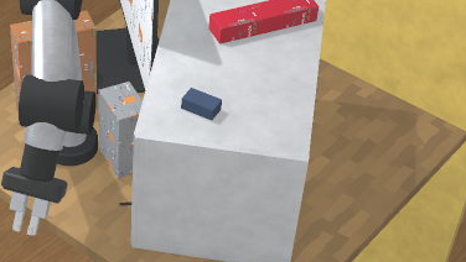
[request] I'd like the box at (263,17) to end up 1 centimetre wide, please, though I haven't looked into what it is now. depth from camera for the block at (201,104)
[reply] 192 centimetres
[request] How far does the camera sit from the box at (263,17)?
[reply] 207 centimetres
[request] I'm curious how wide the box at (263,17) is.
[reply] 6 centimetres
